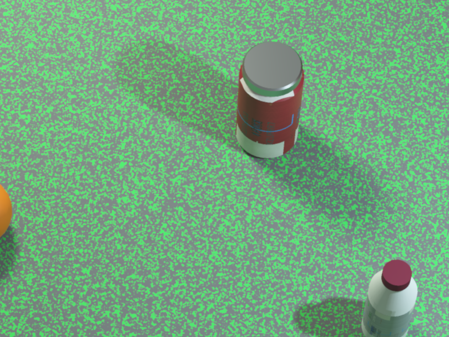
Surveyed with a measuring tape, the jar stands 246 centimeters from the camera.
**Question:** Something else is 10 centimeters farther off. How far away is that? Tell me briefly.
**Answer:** That comes to 256 centimeters.

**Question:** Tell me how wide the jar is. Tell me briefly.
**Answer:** For the jar, the width is 9 centimeters.

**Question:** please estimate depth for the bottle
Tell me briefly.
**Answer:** The depth of the bottle is 234 centimeters.

